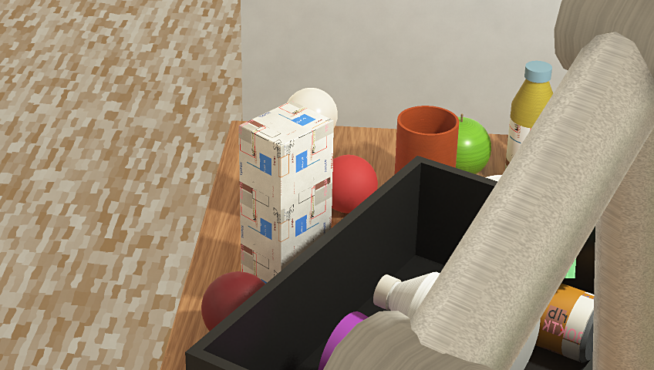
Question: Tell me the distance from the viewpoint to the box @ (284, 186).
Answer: 1.31 m

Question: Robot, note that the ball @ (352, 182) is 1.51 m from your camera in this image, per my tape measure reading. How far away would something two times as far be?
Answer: 3.02 m

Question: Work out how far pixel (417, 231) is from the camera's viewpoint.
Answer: 1.46 m

